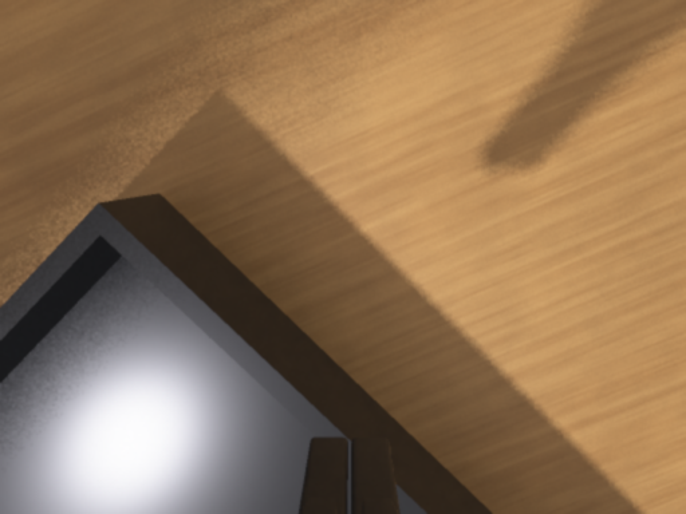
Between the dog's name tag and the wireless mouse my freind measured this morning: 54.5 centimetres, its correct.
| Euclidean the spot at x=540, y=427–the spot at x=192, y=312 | 15.4 centimetres |
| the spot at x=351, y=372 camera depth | 24 centimetres |
